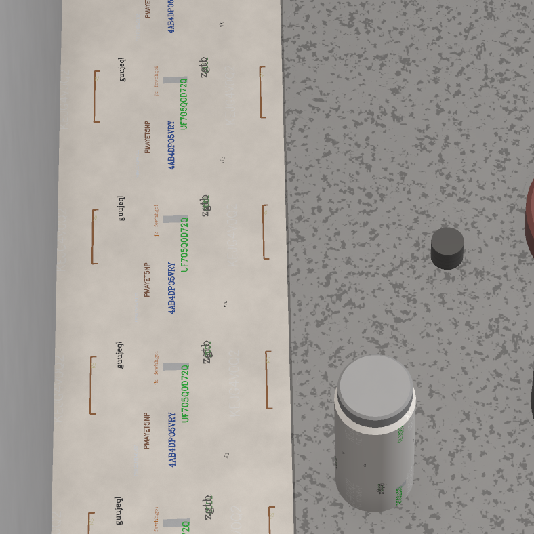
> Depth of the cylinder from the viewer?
2.5 m
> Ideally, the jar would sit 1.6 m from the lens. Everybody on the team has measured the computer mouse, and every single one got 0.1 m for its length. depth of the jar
2.3 m
